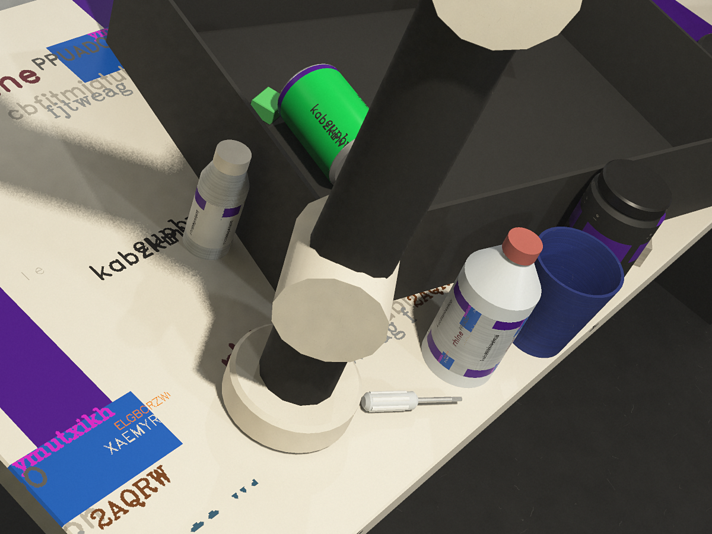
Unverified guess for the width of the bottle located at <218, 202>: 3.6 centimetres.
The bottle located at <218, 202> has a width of 4.1 centimetres.
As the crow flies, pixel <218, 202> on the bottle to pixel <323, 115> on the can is 18.2 centimetres.
